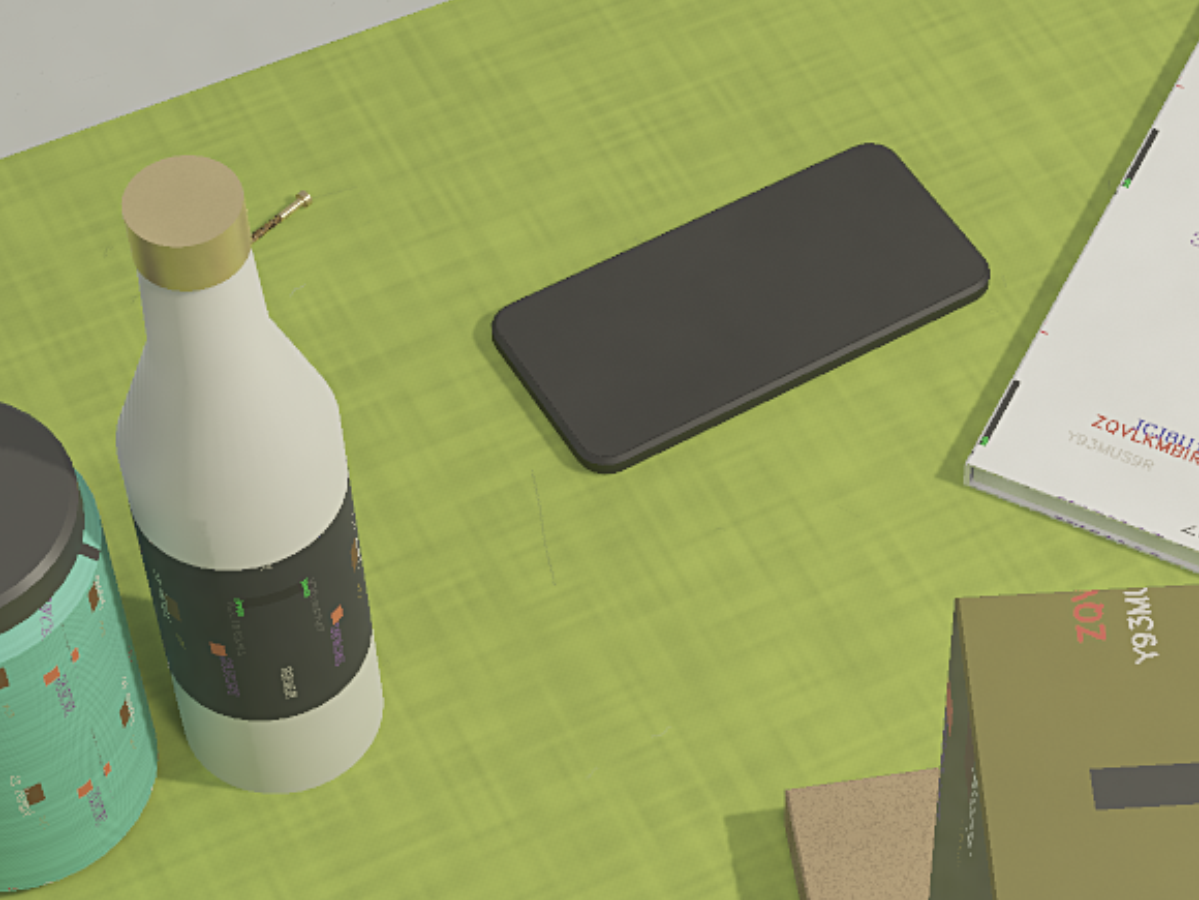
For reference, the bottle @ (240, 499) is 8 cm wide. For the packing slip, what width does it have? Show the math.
Actual span = 8.0 cm, as given
So the width is 8.0 cm.
